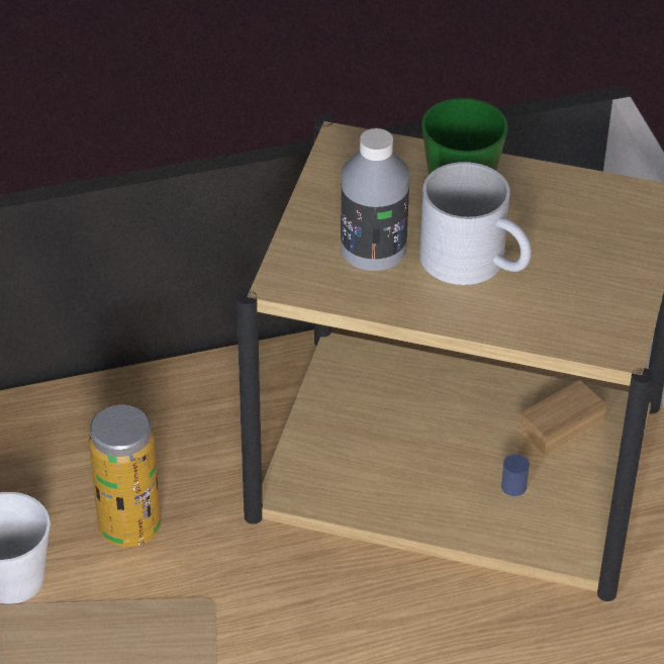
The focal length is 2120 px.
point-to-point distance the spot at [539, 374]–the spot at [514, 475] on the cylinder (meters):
0.18
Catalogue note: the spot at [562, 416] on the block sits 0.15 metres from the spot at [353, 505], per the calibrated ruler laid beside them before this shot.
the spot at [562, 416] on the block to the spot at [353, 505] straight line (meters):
0.15
